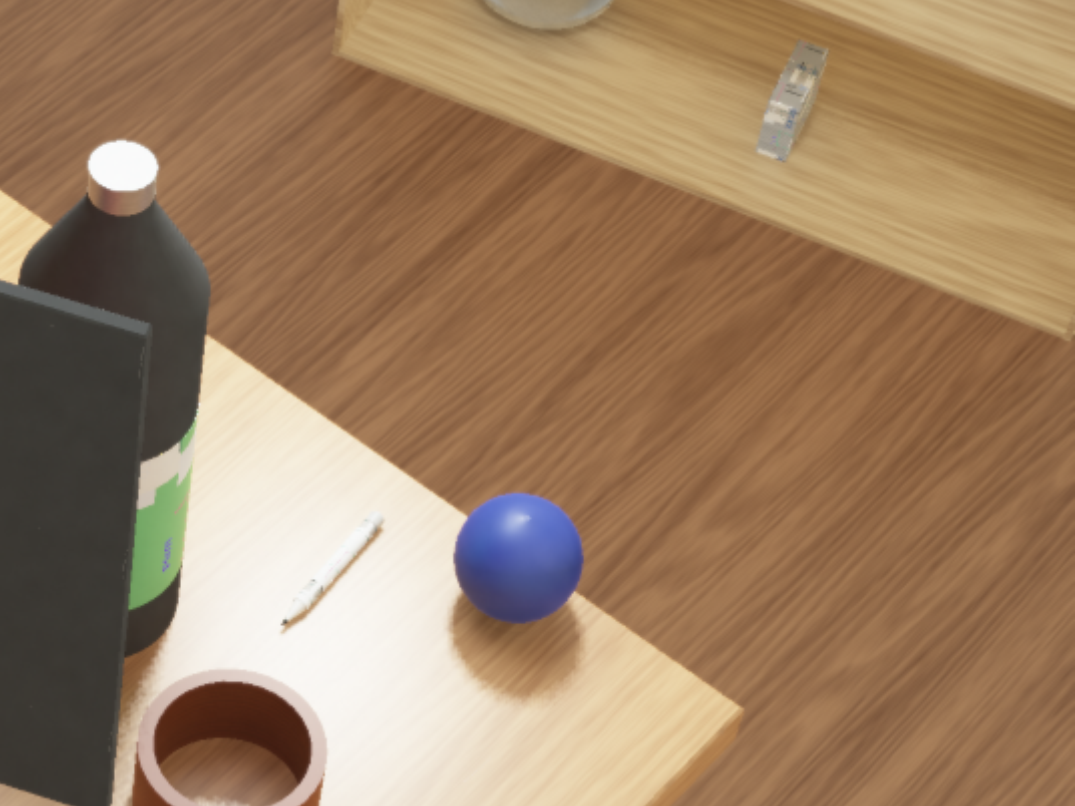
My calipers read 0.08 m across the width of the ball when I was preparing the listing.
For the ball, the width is 0.08 m.
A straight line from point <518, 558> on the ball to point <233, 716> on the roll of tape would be 0.21 m long.
